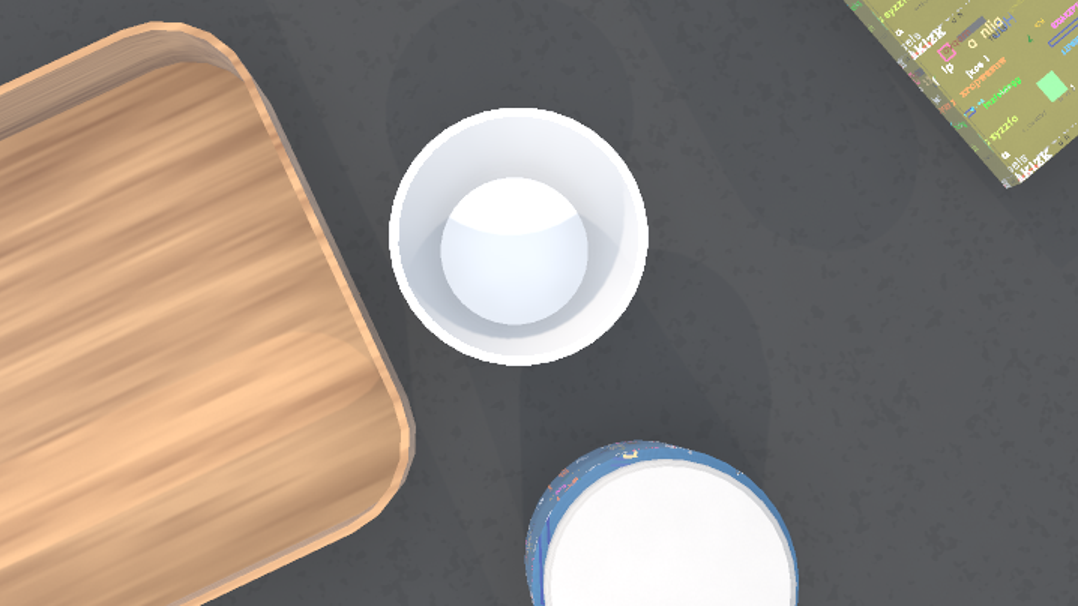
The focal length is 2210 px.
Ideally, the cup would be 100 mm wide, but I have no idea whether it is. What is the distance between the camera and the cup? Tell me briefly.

Depth: 827 mm.

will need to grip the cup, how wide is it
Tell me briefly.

Just about 87 mm.

